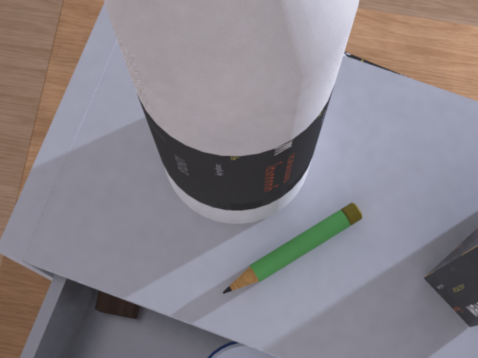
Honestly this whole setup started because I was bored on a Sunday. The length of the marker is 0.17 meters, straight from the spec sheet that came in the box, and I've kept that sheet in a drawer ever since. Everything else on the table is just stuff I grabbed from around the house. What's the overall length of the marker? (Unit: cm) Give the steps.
Real size ≈ 17.0 cm (your figure)
Answer: 17.0 cm
